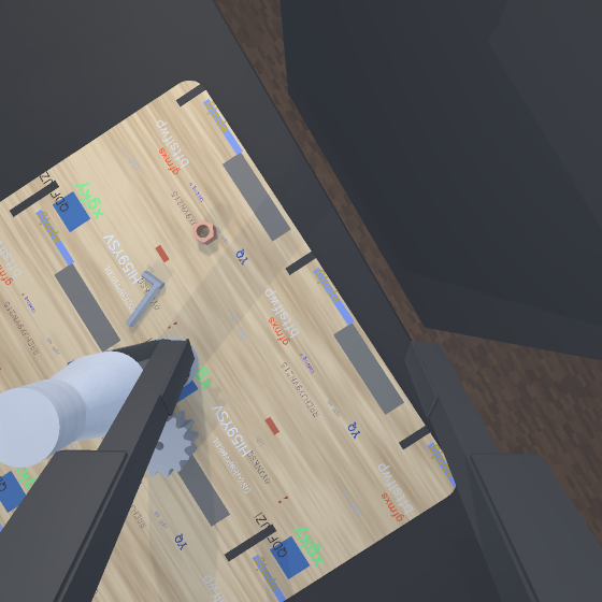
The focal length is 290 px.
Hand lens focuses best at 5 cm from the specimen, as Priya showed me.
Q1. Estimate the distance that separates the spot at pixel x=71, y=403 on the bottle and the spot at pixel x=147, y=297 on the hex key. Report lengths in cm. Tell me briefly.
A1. 12.2 cm

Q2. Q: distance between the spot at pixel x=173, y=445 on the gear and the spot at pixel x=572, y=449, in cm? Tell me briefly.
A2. ~154.4 cm

